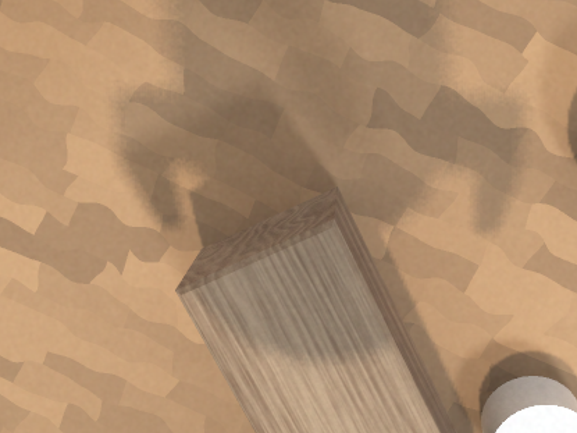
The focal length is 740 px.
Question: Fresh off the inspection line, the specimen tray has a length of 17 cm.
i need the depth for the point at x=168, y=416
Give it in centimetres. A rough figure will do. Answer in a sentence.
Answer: The distance between the lens and the point at x=168, y=416 is 24 cm.

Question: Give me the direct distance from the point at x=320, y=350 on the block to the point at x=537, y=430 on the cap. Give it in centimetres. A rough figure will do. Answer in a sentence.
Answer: The vector from the point at x=320, y=350 on the block to the point at x=537, y=430 on the cap has a length of 7 cm.

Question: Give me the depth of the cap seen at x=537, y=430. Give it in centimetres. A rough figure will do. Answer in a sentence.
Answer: Relative to the camera, the cap seen at x=537, y=430 sits at a depth of 21 cm.

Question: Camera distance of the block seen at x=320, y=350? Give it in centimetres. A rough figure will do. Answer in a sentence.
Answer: The block seen at x=320, y=350 has a depth from the camera of 19 cm.

